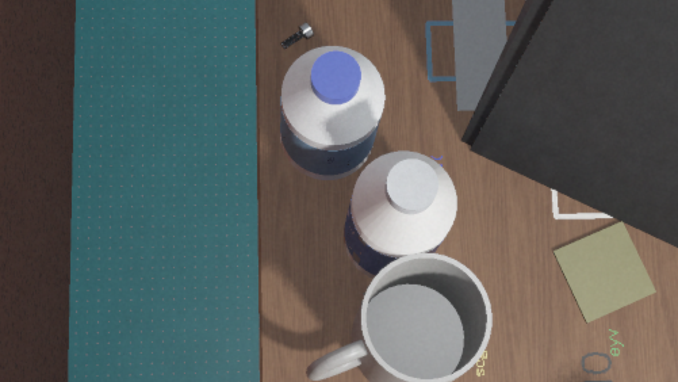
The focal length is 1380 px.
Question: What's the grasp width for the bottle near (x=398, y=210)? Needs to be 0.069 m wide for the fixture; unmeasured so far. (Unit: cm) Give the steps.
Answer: Depth ≈ 83.2 cm
Edges: (375, 160), (414, 252)
Apparent size = √((414 - 375)² + (252 - 160)²) = 100 px
True size = depth × apparent size / focal length = 83.2 × 100 / 1380 = 6.0 cm
